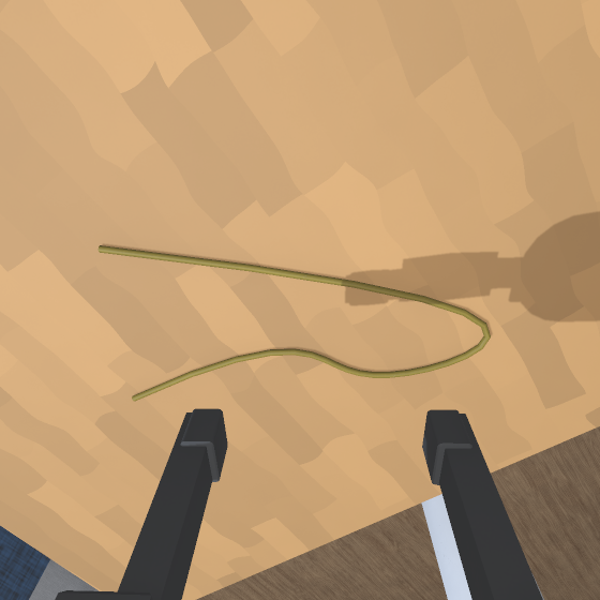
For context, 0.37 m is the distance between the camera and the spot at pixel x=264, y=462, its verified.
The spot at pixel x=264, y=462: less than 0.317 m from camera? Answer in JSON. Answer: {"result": false}
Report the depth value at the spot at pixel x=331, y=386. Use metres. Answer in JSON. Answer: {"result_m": 0.333}
